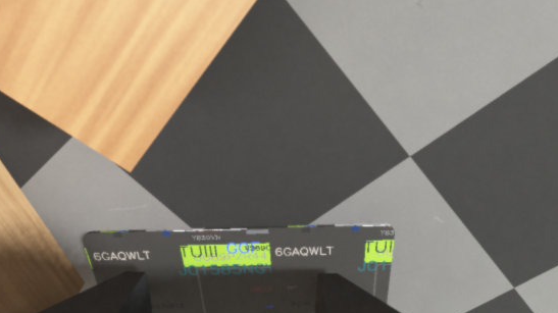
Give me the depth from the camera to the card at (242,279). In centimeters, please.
About 11.7 centimeters.

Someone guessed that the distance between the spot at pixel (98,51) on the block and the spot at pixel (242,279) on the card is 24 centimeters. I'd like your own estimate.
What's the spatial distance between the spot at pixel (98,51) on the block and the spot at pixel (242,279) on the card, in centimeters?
About 8.2 centimeters.

